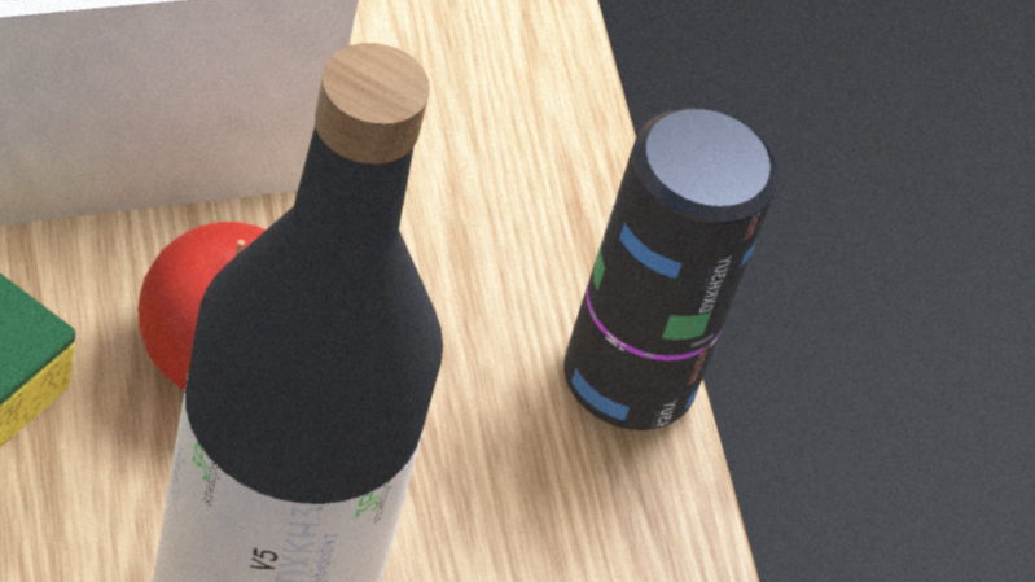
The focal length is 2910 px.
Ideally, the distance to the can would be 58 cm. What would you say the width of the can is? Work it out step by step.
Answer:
Distance from the camera ≈ 105.9 cm
Edges: (600, 245), (734, 293)
Span in the image = √((734 - 600)² + (293 - 245)²) = 142 px
Actual span = distance from the camera × span in the image / focal length = 105.9 × 142 / 2910 = 5.2 cm
